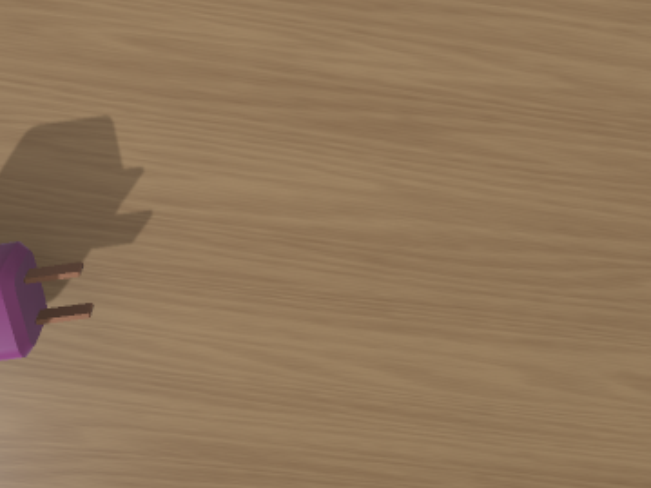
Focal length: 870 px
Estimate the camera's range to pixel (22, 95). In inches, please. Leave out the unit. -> 8.8
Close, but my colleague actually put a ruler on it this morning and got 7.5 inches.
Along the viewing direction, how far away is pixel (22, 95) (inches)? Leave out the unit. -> 7.5
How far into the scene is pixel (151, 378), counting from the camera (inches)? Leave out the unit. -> 8.8
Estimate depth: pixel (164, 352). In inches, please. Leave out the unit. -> 8.7
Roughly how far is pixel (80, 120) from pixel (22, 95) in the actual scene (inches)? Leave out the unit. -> 0.5
